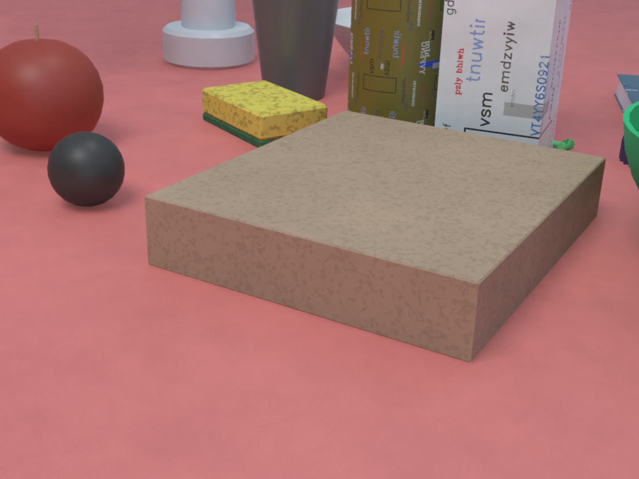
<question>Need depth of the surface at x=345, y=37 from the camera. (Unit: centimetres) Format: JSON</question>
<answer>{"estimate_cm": 80.8}</answer>
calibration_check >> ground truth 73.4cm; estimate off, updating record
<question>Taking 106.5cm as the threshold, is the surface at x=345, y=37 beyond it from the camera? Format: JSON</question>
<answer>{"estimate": false}</answer>
